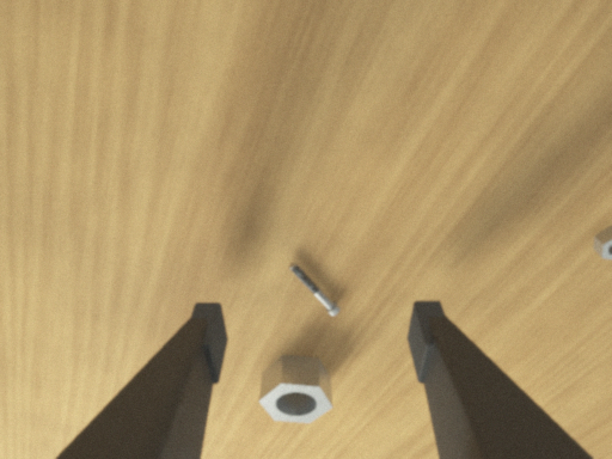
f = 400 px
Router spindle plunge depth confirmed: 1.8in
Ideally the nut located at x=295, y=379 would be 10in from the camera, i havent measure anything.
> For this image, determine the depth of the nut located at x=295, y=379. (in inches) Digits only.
6.1
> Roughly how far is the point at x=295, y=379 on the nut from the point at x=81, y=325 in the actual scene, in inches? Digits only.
3.3
